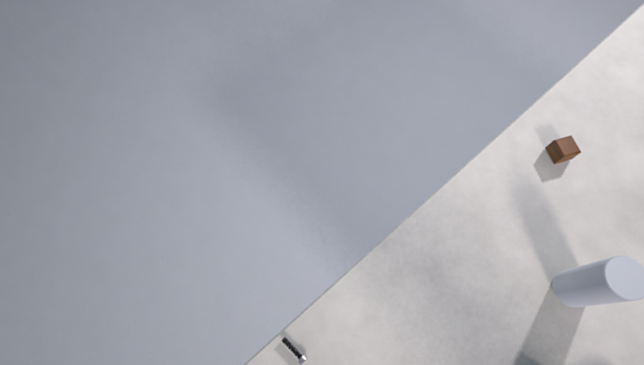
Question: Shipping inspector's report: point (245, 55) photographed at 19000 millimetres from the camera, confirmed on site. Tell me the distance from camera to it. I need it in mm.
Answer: It looks closer to 1512 millimetres, so I'd double-check that 19000 millimetres.

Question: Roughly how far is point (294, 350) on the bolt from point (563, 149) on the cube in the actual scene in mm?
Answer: 342 millimetres

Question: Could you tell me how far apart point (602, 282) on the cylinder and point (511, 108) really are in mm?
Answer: 1219 millimetres

